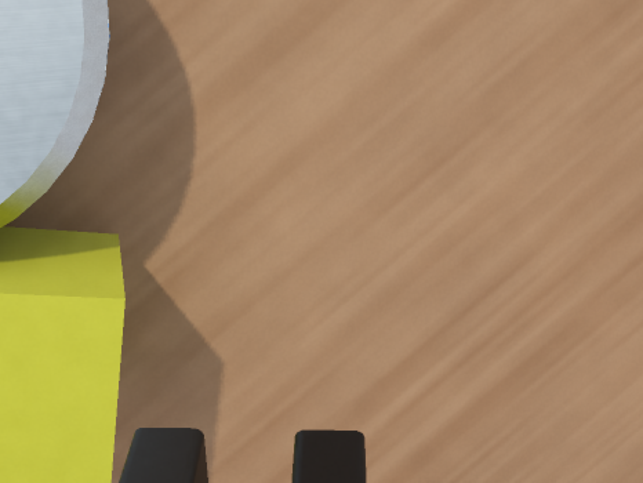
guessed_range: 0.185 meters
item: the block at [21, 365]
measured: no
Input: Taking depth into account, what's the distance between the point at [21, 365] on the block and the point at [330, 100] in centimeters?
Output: From the point at [21, 365] on the block to the point at [330, 100] it is 8.8 centimetres.
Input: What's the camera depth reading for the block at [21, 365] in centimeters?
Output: Relative to the camera, the block at [21, 365] sits at a depth of 14.5 centimetres.
